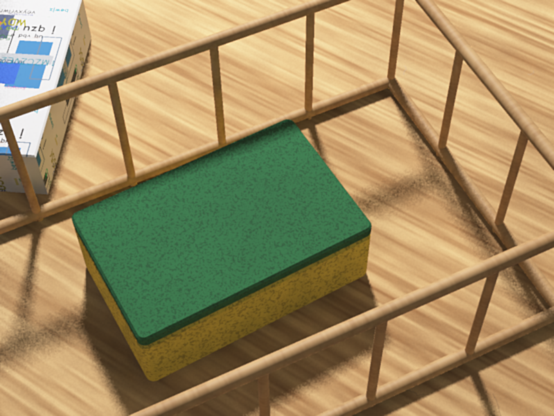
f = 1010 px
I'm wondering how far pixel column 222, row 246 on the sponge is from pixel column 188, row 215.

approximately 0.9in

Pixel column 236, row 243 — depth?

approximately 16.7in

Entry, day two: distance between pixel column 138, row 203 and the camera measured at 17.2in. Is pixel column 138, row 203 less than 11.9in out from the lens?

no

